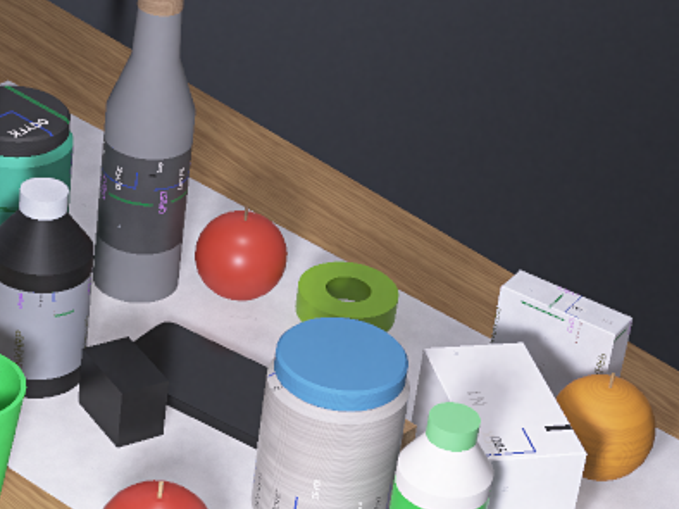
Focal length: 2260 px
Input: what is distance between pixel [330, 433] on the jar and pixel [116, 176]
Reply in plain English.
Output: They're about 0.3 m apart.
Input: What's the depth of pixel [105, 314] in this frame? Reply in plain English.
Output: That's 1.55 m.
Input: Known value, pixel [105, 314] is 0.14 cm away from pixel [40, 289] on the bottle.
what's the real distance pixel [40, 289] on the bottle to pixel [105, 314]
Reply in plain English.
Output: About 0.14 m, going by the photo. Is 0.14 cm a typo?
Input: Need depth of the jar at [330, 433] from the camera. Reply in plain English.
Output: 1.31 m, roughly.
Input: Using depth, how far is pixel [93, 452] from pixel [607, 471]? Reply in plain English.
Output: About 0.32 m.
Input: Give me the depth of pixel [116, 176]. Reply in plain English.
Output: Its depth is about 1.52 m.
